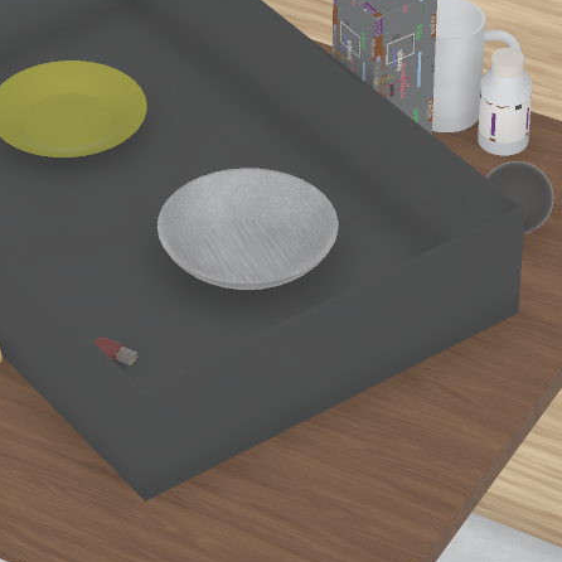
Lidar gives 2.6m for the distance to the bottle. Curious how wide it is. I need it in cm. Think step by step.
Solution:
Distance from the camera ≈ 260.0 cm (given)
Endpoints: (481, 100), (530, 102)
Size in pixels = √((530 − 481)² + (102 − 100)²) = 49 px
Focal length ≈ 3040 px
Physical size = distance from the camera × size in pixels / focal length = 260.0 × 49 / 3040 = 4.2 cm
